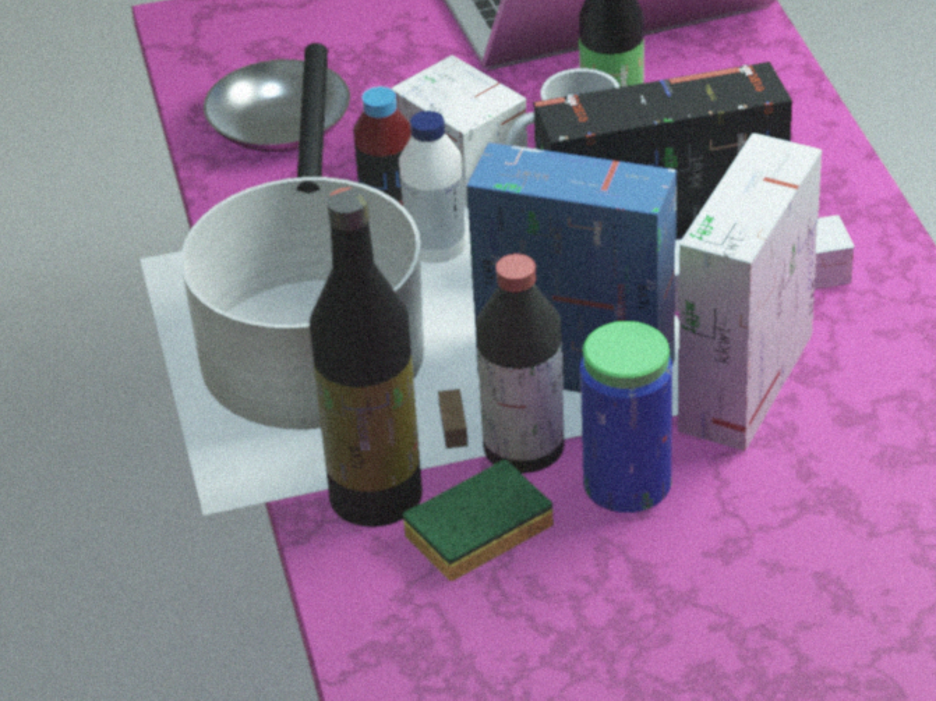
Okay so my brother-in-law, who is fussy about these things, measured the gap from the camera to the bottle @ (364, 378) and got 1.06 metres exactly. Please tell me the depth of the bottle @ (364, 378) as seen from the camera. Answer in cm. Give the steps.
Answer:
Depth = 106.0 cm (from the question)
So the depth is 106.0 cm.
